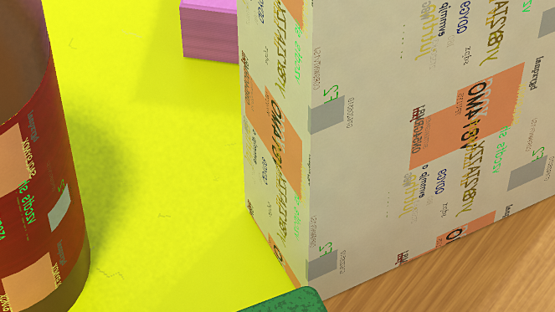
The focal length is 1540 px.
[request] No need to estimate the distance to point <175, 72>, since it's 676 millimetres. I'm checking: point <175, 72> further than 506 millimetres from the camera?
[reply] Yes
